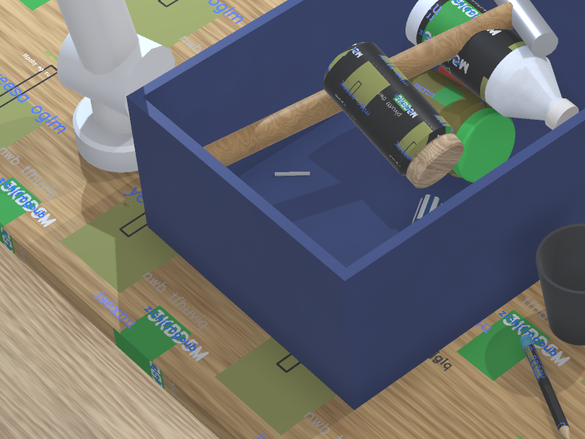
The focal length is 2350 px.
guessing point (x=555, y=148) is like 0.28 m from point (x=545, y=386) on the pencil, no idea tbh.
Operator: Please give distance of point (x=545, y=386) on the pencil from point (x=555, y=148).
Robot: around 0.21 m
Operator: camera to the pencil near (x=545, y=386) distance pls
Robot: around 2.04 m
